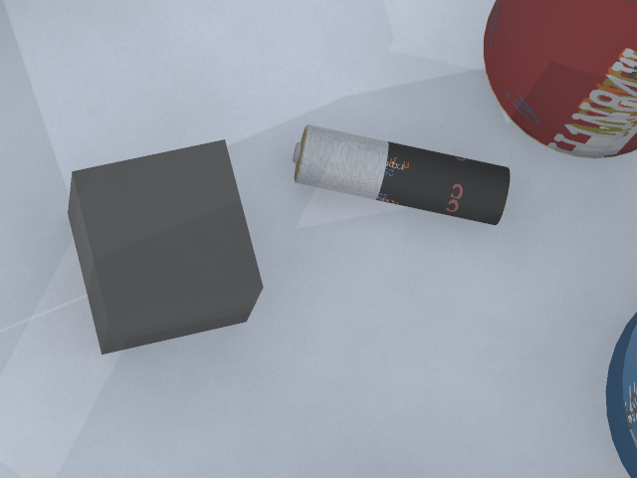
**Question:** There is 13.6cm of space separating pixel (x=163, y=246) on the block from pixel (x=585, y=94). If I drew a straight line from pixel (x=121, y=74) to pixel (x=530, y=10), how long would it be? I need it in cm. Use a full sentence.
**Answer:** Pixel (x=121, y=74) and pixel (x=530, y=10) are 13.7cm apart.

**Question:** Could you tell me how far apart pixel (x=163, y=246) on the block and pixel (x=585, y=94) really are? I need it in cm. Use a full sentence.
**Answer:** From pixel (x=163, y=246) on the block to pixel (x=585, y=94) it is 13.6cm.

